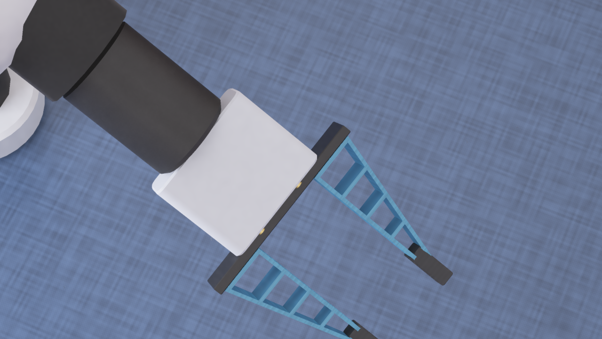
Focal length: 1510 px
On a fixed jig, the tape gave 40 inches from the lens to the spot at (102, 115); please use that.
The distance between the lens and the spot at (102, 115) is 40 inches.
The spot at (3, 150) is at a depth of 59.7 inches.
